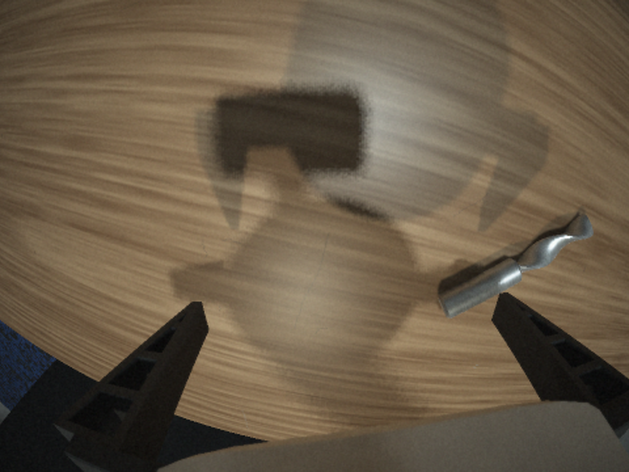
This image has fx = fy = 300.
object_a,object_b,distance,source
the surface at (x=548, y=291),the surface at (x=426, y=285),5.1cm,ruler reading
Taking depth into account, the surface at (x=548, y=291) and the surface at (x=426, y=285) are 5.1cm apart.
